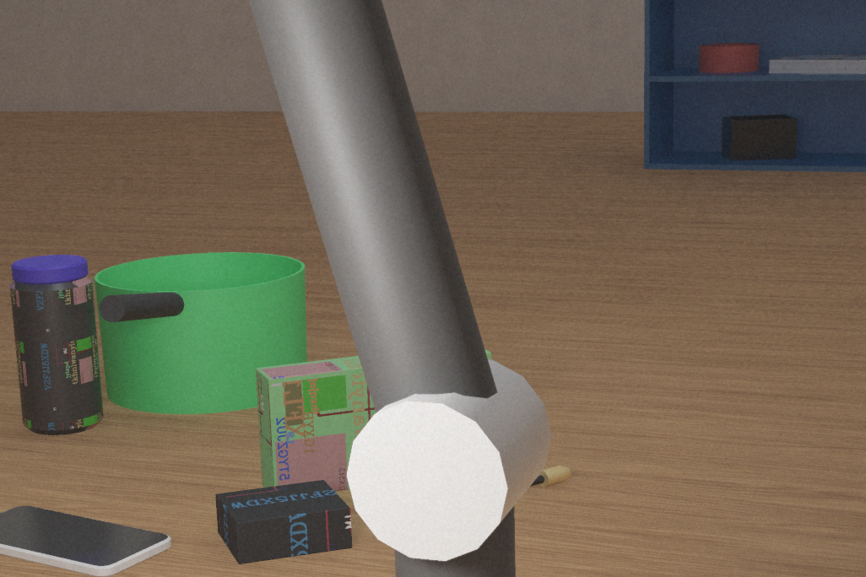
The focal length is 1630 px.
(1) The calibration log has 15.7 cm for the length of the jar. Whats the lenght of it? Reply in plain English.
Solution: Along its longest axis, the jar measures 15.7 cm.
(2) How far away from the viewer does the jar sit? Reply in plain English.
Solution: Measured from the camera, the jar is 141.7 cm away.
